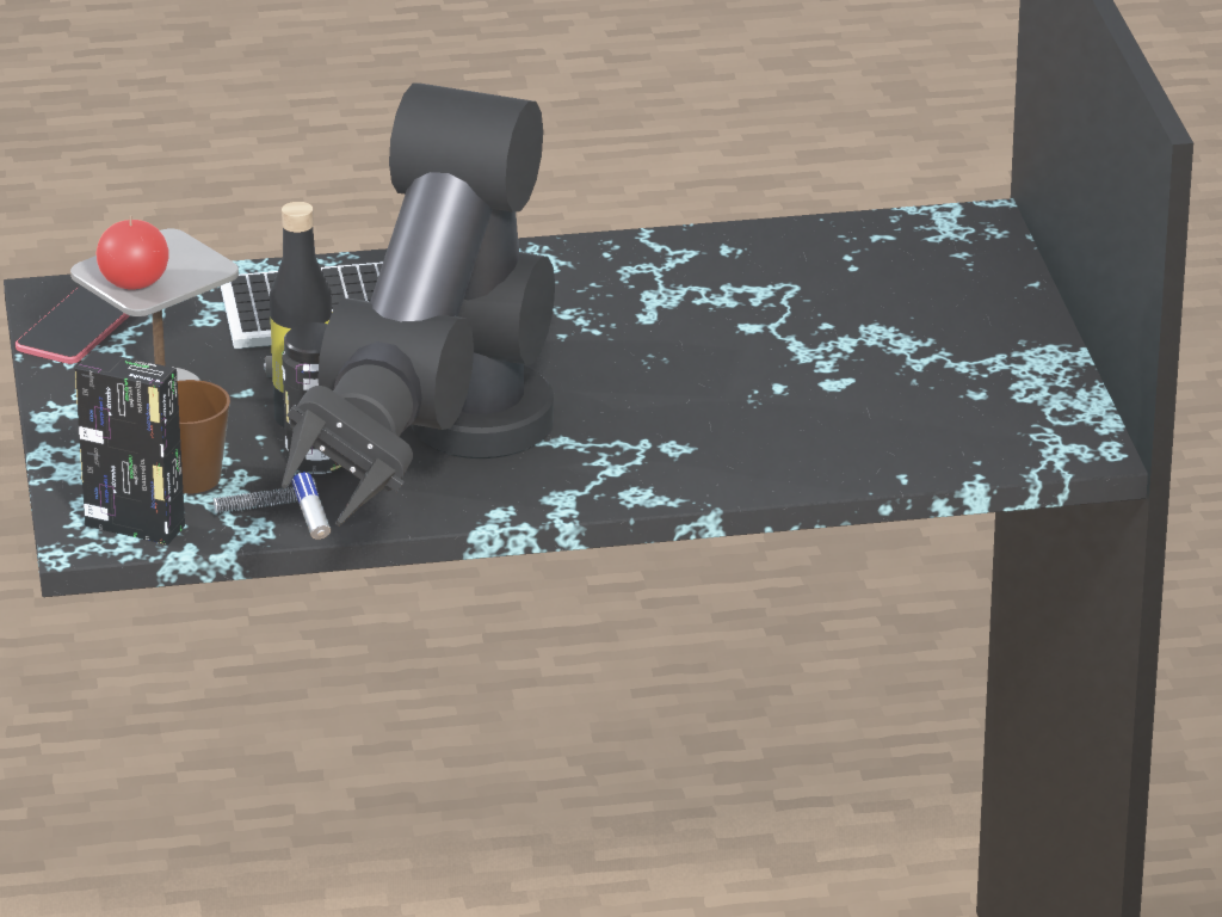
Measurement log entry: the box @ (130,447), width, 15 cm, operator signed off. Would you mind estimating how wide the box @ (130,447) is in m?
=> 0.15 m
